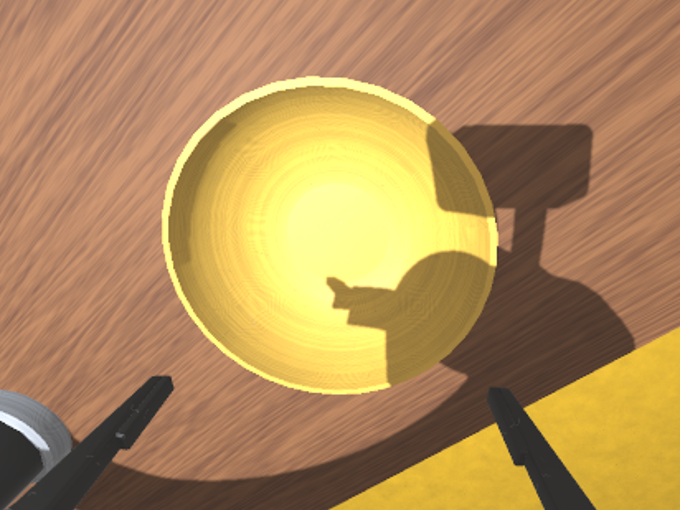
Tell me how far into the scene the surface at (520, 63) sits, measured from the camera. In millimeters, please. 154
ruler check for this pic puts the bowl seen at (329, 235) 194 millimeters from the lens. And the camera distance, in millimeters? 194
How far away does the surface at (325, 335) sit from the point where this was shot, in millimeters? 200
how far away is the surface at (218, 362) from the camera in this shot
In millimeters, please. 245
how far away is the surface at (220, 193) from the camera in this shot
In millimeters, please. 170
